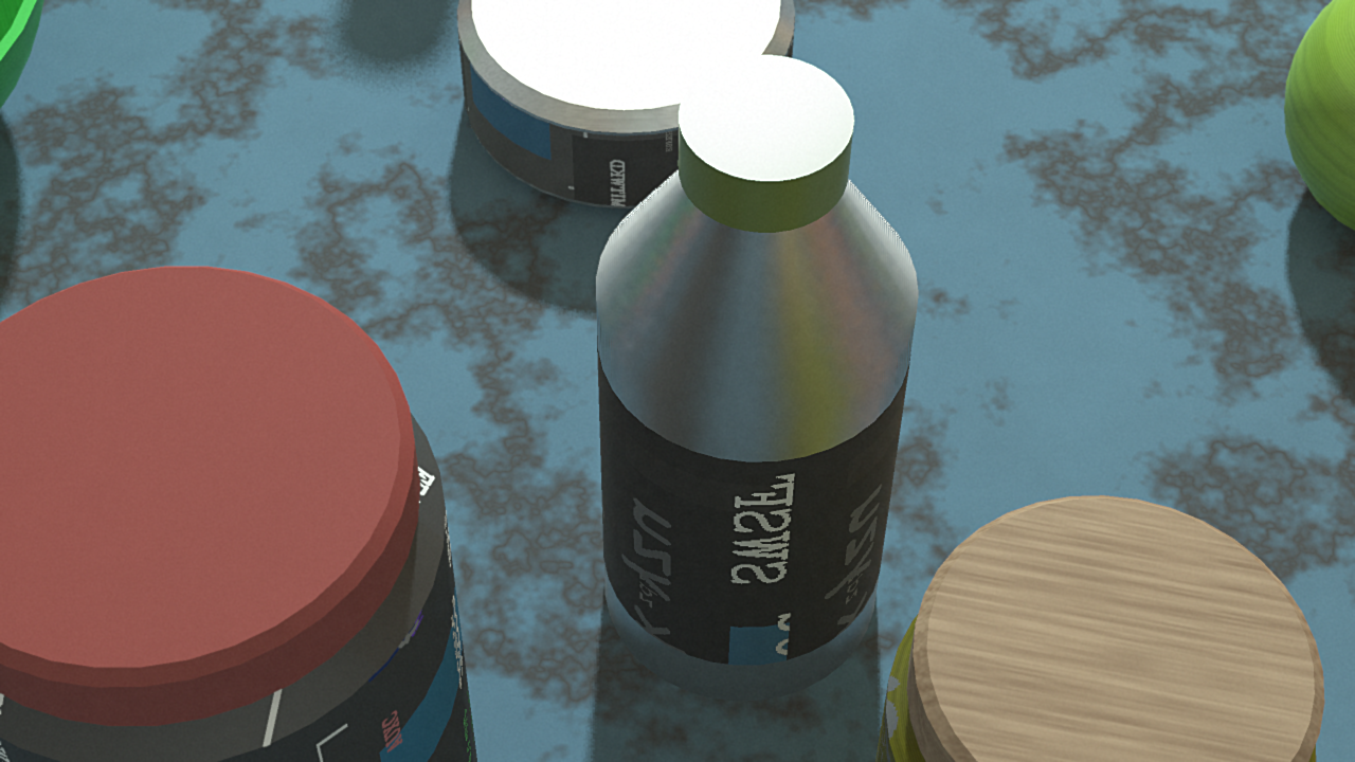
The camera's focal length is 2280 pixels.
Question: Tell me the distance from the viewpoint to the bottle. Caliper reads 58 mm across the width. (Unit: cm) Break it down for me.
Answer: Physical size = 5.8 cm (your figure)
Endpoints: (598, 377), (907, 377)
Size in pixels = 907 − 598 = 309 px
Depth = focal length × physical size ÷ size in pixels = 2280 × 5.8 ÷ 309 = 42.8 cm
